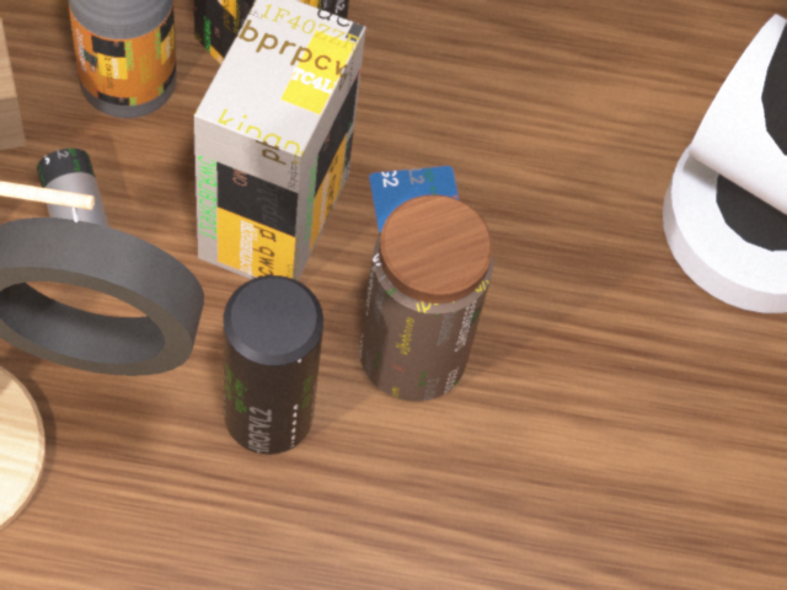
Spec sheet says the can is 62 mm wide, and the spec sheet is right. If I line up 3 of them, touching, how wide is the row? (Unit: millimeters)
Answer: 186 mm
